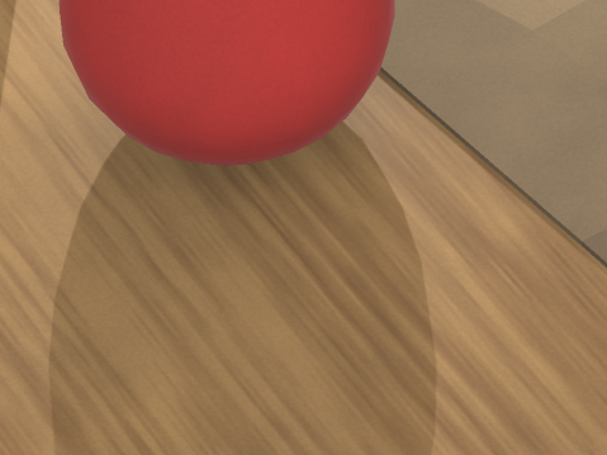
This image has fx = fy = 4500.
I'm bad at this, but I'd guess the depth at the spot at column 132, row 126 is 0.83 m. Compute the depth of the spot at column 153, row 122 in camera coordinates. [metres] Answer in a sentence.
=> The range from the camera to the spot at column 153, row 122 is 0.962 m.
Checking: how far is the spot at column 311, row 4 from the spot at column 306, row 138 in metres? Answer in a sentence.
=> A straight line from the spot at column 311, row 4 to the spot at column 306, row 138 would be 0.035 m long.
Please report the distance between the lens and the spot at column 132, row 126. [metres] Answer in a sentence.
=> The camera sees the spot at column 132, row 126 at a depth of 0.969 m.
